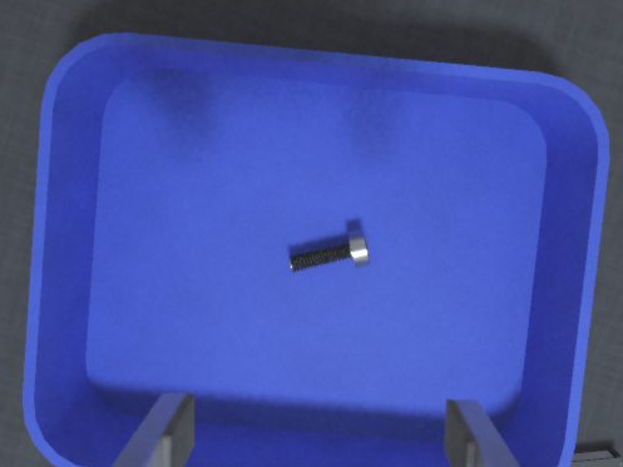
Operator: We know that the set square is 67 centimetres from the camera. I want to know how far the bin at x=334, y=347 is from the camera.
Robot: roughly 31.1 centimetres
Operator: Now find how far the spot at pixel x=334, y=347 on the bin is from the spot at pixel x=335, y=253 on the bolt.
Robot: roughly 5.3 centimetres
